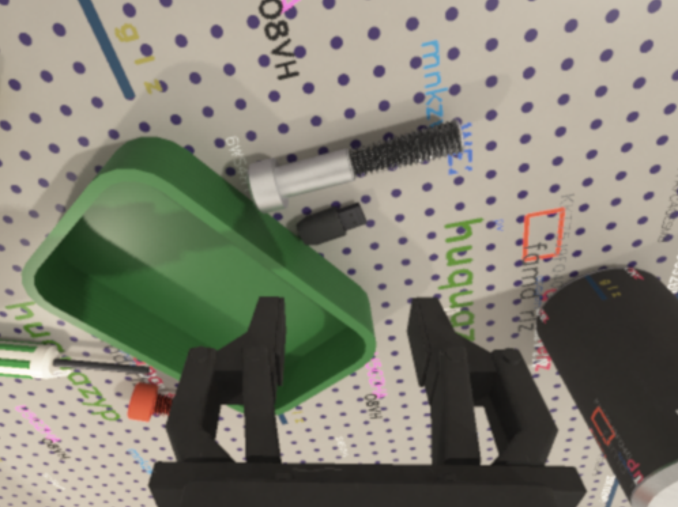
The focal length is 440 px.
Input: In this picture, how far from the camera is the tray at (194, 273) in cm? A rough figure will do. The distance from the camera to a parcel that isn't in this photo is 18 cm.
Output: That's 25 cm.
